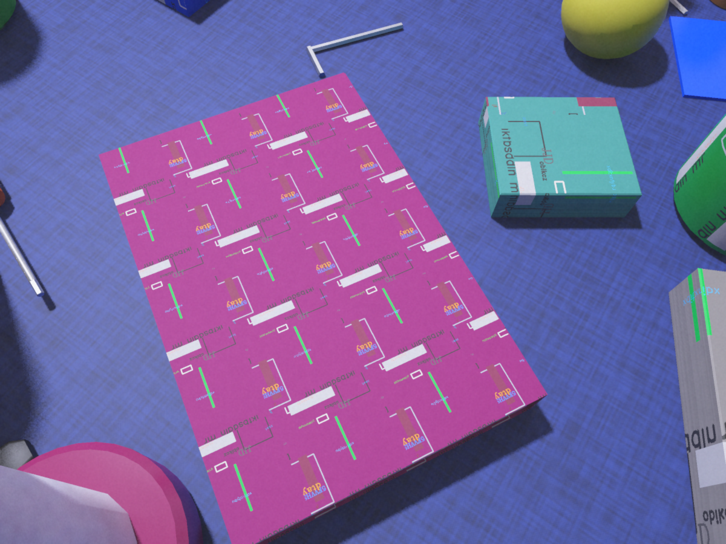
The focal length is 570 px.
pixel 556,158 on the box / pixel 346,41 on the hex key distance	0.18 meters
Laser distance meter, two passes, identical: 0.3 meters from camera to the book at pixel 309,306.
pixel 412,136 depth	0.391 meters
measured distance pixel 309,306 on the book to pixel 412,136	0.157 meters
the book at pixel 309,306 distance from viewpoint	0.3 meters
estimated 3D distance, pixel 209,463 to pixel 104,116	0.259 meters
